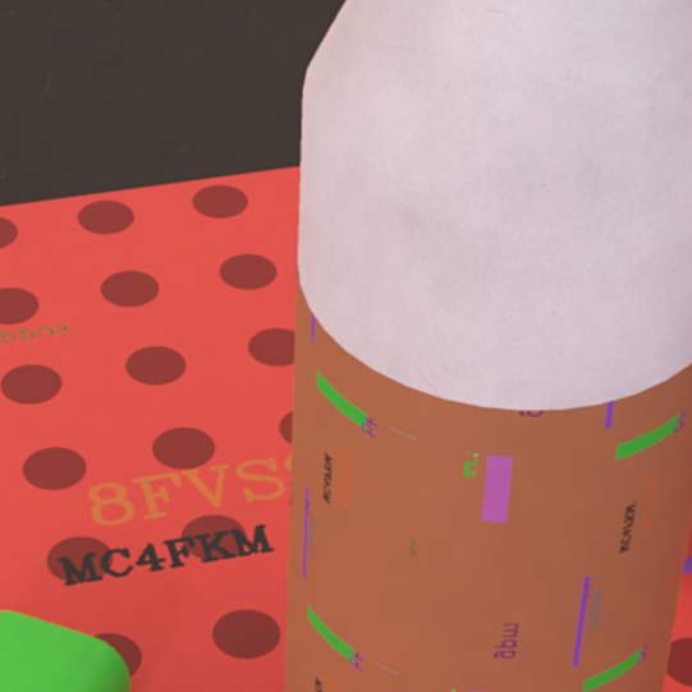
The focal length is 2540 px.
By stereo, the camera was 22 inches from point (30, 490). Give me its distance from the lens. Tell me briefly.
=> The distance between the lens and point (30, 490) is 22 inches.
